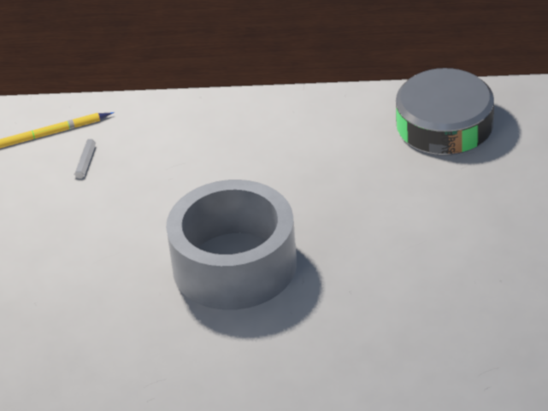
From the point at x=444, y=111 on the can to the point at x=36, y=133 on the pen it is 0.36 m.
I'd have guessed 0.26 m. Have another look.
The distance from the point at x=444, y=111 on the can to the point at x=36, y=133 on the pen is 0.36 m.
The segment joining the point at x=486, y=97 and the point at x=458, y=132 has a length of 0.04 m.
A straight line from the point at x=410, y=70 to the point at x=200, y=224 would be 1.45 m long.
